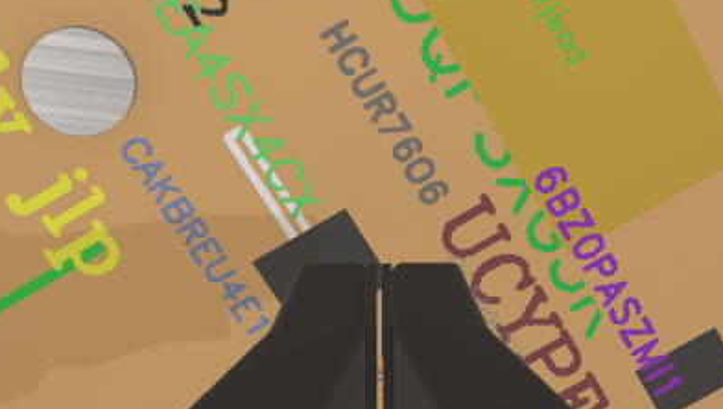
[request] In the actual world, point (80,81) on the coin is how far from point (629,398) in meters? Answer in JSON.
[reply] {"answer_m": 0.114}
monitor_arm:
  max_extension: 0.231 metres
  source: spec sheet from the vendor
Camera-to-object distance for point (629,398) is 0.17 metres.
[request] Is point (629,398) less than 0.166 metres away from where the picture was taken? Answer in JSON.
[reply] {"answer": false}
